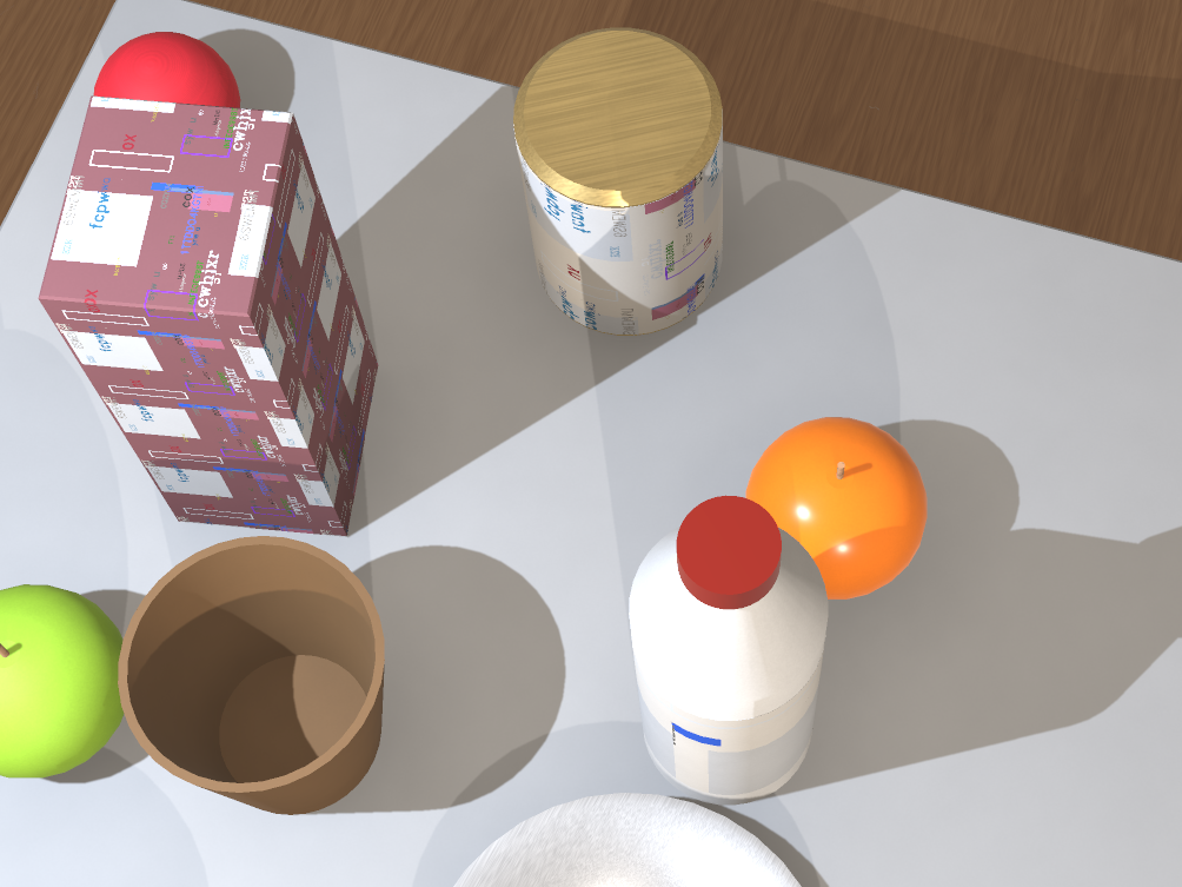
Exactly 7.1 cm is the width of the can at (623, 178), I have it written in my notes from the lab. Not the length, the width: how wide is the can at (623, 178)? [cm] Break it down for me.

True span ≈ 7.1 cm (as stated)
Answer: 7.1 cm
